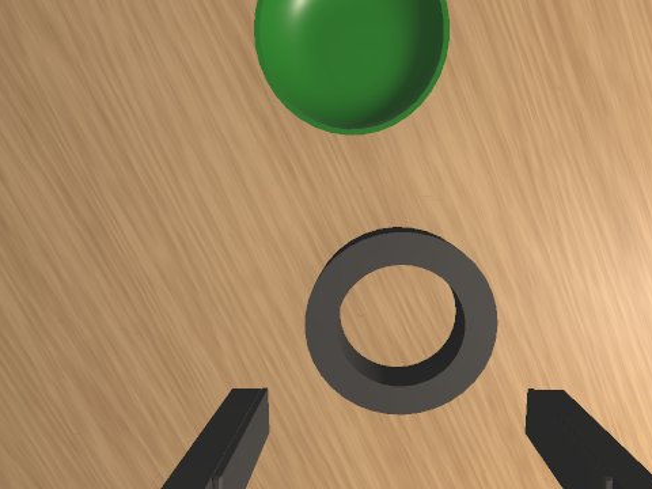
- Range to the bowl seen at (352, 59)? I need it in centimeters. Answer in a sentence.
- The range from the camera to the bowl seen at (352, 59) is 20.7 centimeters.
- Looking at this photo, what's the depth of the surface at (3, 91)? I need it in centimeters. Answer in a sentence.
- The range from the camera to the surface at (3, 91) is 24 centimeters.
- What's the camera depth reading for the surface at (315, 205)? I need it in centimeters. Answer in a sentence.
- Seen from the camera, the surface at (315, 205) lies at a depth of 22.8 centimeters.
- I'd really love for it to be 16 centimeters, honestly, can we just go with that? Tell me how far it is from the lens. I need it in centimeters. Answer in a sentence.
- The distance between the lens and the surface at (315, 205) is 22.8 centimeters.
